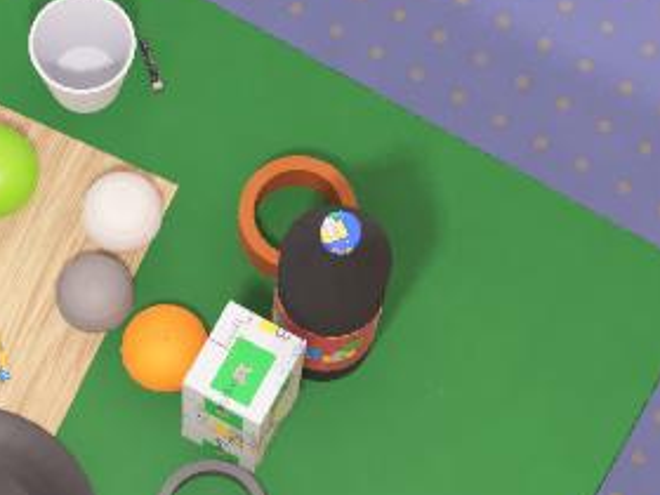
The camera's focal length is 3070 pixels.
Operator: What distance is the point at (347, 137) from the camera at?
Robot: Roughly 2.67 m from the viewpoint.
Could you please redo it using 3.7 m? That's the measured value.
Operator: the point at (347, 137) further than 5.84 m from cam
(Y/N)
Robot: N.
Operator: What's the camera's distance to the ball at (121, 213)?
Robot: Depth: 3.56 m.
